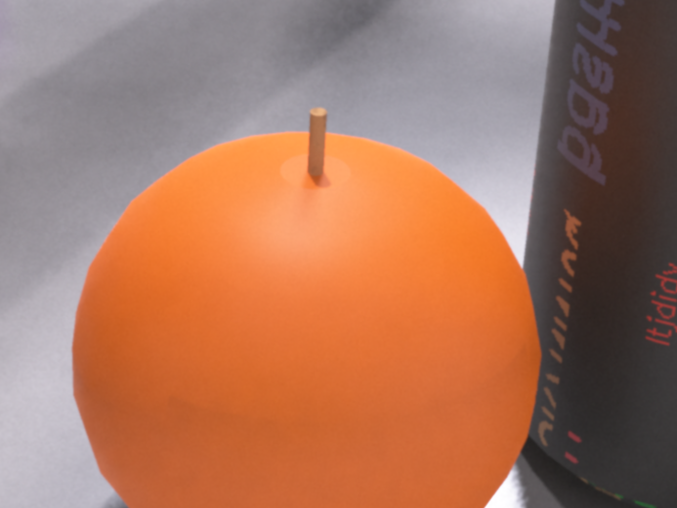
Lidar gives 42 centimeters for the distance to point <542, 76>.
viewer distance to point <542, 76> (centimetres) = 42
